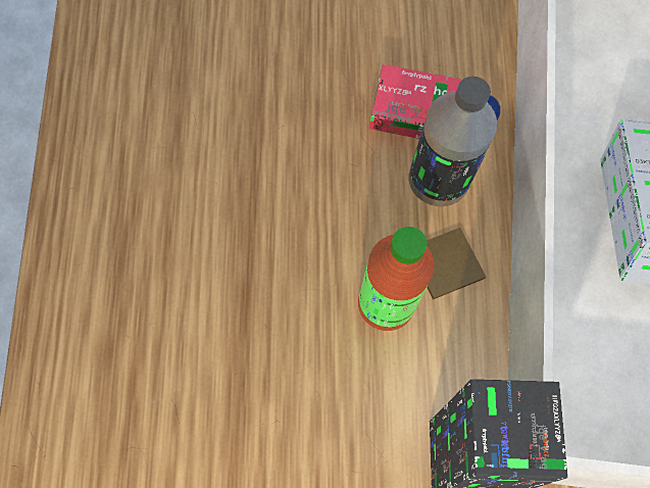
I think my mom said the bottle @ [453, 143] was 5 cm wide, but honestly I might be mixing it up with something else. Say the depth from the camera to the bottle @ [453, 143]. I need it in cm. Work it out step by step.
Actual size ≈ 6.4 cm
Opposite edges: (422, 130), (485, 151)
Size in the image = √((485 − 422)² + (151 − 130)²) = 66 px
Focal length ≈ 790 px
Depth = focal length × actual size ÷ size in the image = 790 × 6.4 ÷ 66 = 76.6 cm
